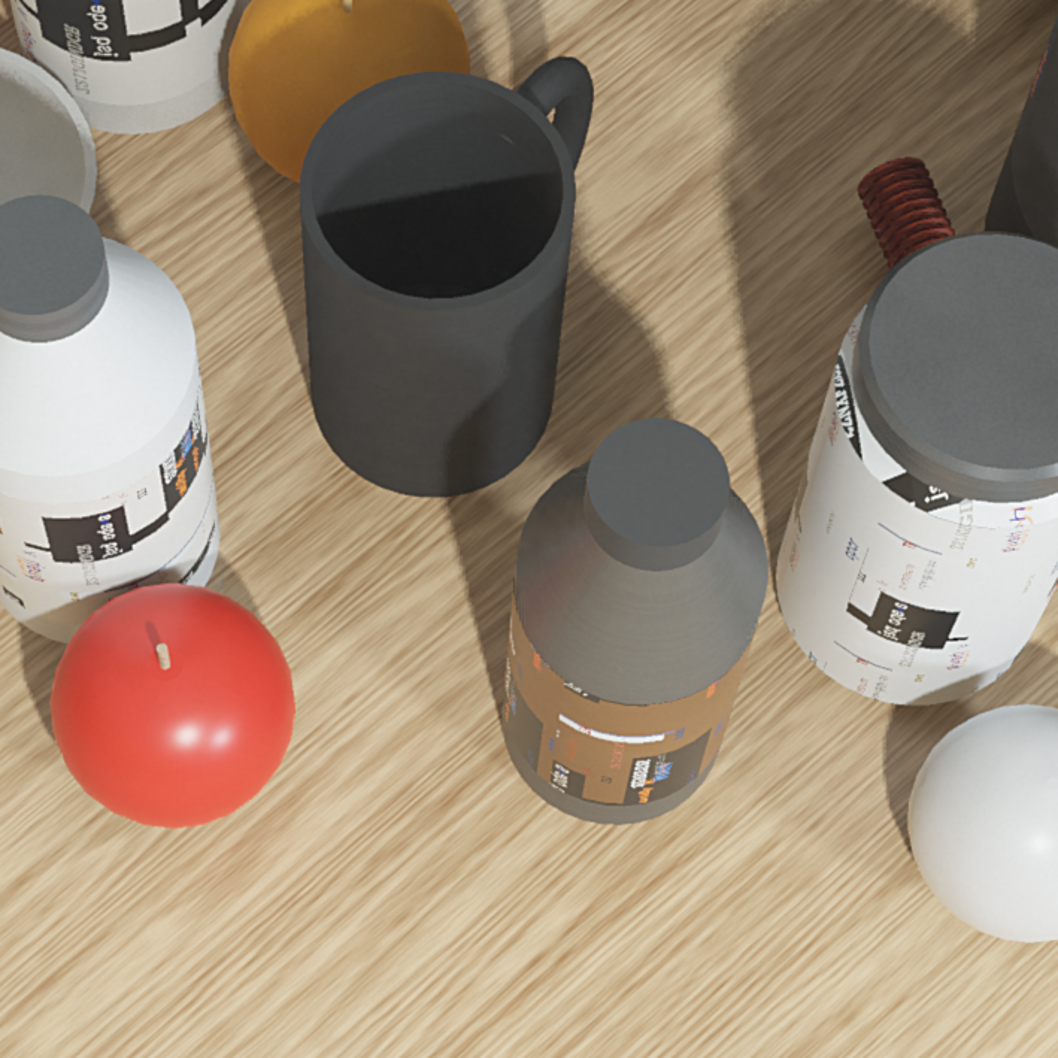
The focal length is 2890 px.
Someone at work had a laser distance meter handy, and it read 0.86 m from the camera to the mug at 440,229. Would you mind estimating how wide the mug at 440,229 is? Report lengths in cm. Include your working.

Depth ≈ 86.0 cm (your figure)
Edge pixels: (304, 251), (564, 286)
Size in the image = √((564 - 304)² + (286 - 251)²) = 262 px
Actual size = depth · size in the image / focal length = 86.0 · 262 / 2890 = 7.8 cm
